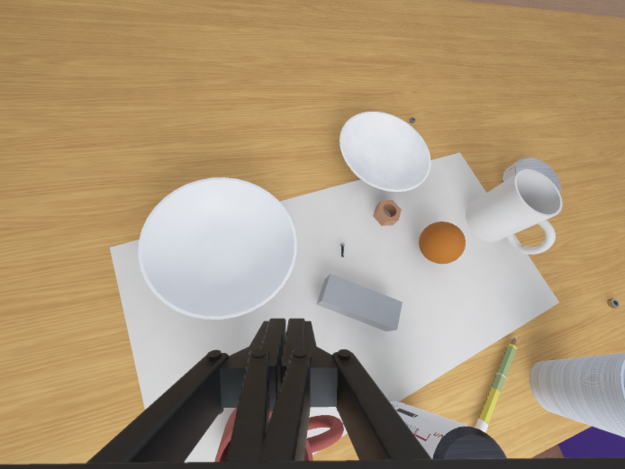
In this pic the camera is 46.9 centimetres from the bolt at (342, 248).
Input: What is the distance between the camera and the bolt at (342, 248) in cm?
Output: 46.9 centimetres
